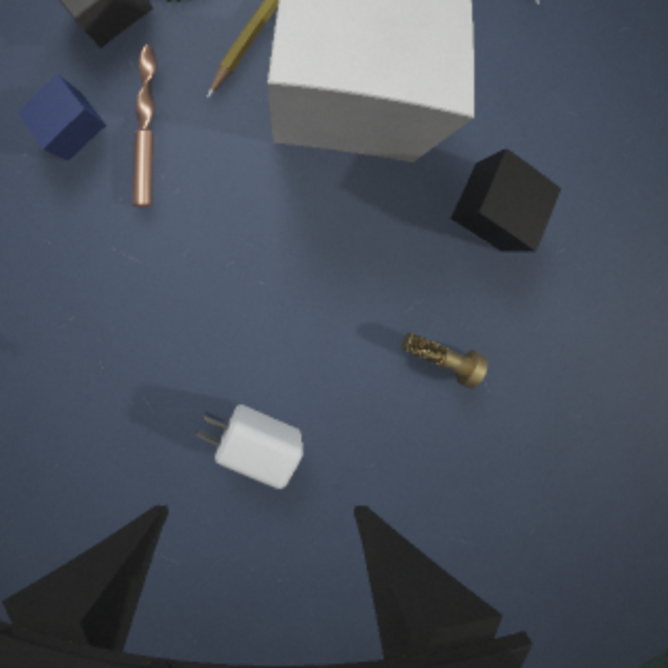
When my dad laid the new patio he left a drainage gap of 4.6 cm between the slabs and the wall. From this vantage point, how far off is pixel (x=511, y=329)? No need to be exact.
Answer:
27 cm.
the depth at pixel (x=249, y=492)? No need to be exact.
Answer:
27 cm.
